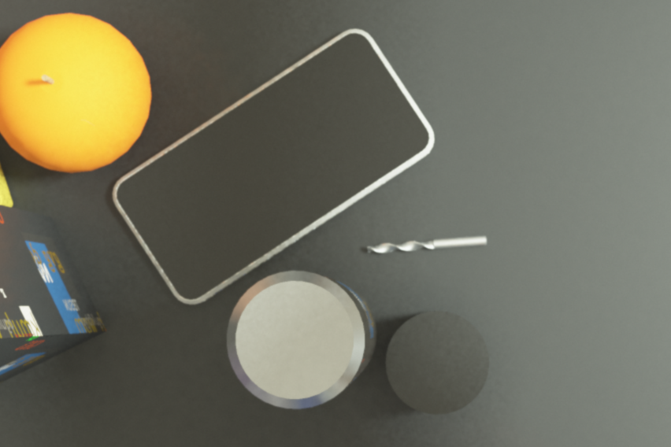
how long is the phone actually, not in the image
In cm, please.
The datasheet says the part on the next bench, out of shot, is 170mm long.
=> Around 14.5 centimetres long.
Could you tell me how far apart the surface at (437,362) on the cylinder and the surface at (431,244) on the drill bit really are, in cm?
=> I get 6.7 centimetres.
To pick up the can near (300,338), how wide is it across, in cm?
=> Just about 5.5 centimetres.
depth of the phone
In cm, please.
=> Depth: 65.5 centimetres.
